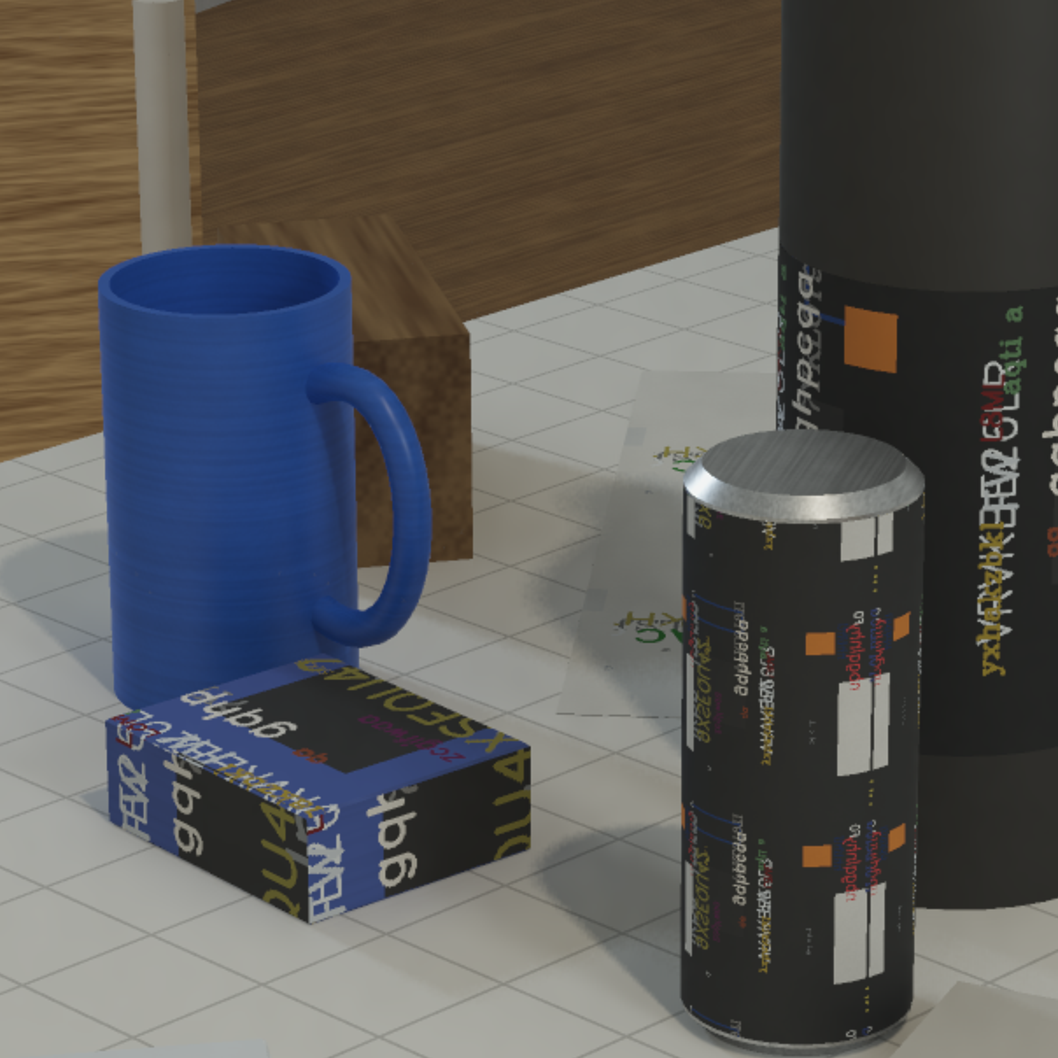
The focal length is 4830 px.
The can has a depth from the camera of 105.7 centimeters.
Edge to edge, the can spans 5.2 centimeters.
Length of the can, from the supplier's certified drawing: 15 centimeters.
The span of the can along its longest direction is 15 centimeters.
